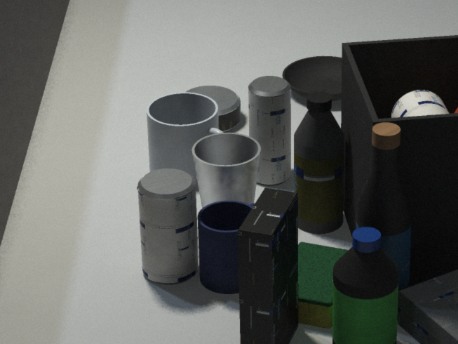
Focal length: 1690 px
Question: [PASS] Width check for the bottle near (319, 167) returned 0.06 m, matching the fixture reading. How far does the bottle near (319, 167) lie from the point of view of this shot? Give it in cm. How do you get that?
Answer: True size = 6.0 cm, as given
Opposite edges: (294, 162), (343, 162)
Size in pixels = 343 - 294 = 49 px
Distance = focal length * true size / size in pixels = 1690 * 6.0 / 49 = 206.9 cm
